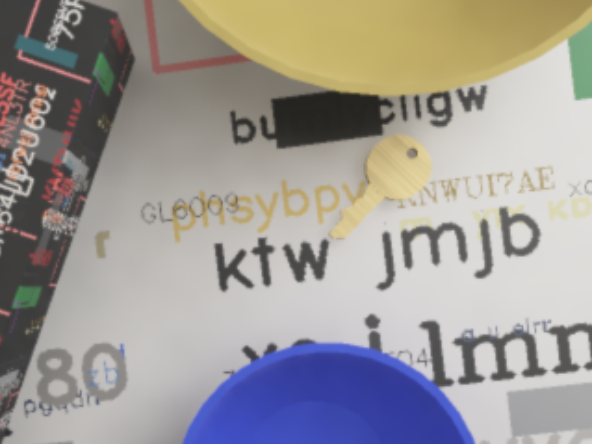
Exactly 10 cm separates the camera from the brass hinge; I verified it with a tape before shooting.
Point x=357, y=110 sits 27.9 cm from the camera.
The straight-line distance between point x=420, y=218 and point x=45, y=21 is 14.6 cm.
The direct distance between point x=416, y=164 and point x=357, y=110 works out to 2.9 cm.
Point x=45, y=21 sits 22.2 cm from the camera.
